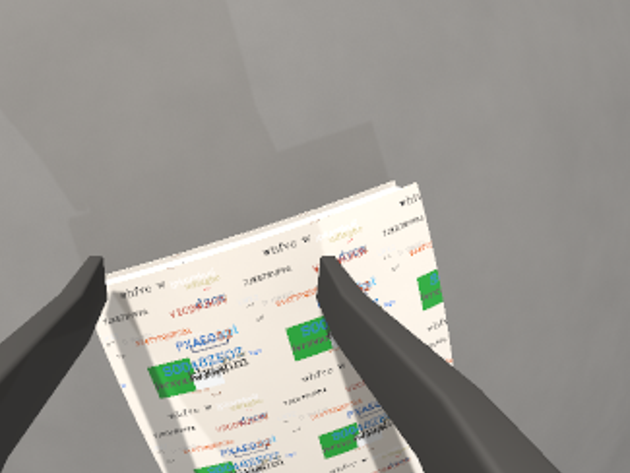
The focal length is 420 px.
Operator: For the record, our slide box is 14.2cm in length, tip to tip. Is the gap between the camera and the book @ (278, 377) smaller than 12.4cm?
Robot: No
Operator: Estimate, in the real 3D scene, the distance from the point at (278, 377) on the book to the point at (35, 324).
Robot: 9cm
